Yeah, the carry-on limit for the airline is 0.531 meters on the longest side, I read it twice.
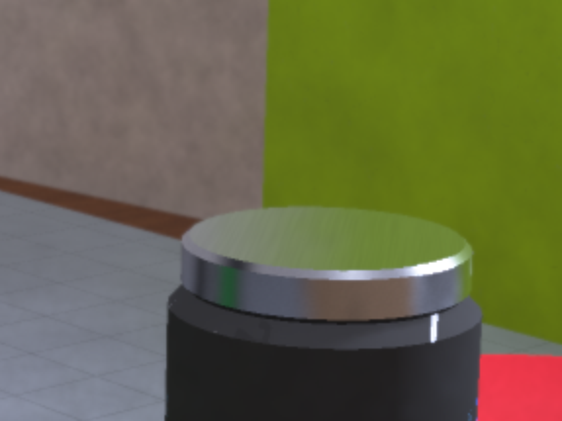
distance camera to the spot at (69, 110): 4.488 meters.
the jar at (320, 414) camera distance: 0.61 meters.
